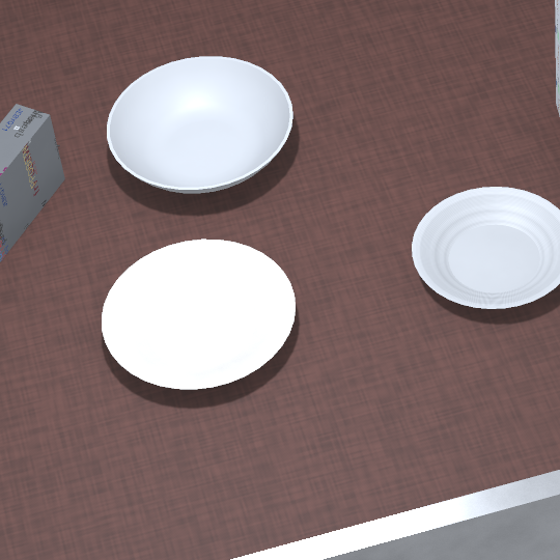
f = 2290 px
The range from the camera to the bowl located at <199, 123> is 216 centimetres.
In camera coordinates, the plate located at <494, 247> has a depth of 201 centimetres.
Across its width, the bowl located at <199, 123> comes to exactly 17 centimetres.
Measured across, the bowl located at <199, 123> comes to 17 centimetres.
